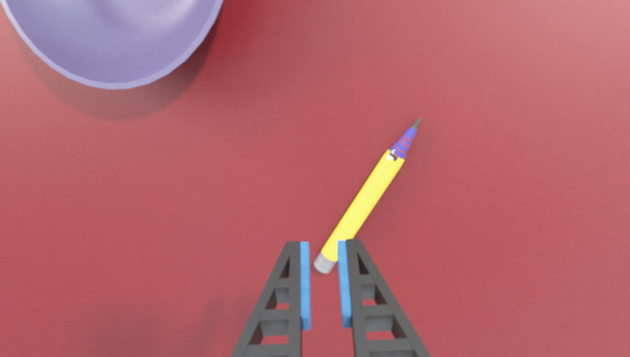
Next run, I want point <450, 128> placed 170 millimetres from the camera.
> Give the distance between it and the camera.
I'd say 223 millimetres.
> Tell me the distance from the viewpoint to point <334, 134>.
About 239 millimetres from the camera.
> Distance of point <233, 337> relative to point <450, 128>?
About 186 millimetres, straight-line.
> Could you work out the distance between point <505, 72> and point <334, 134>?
Around 89 millimetres, point to point.
